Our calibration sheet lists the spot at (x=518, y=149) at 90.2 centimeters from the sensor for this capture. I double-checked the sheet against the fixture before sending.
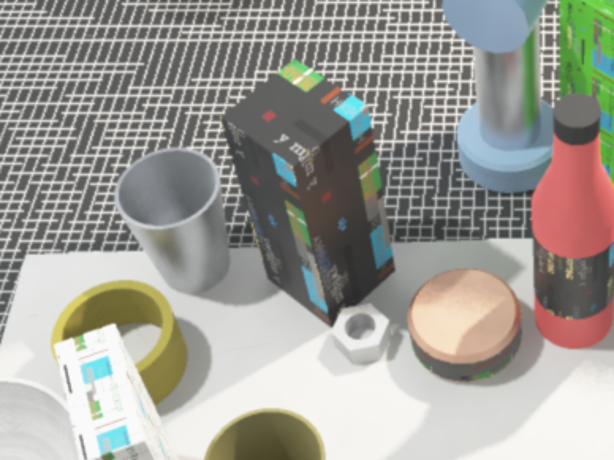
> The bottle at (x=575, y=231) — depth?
The distance from the camera to the bottle at (x=575, y=231) is 73 centimeters.
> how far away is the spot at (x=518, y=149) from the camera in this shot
Measured from the camera, the spot at (x=518, y=149) is 90.2 centimeters away.
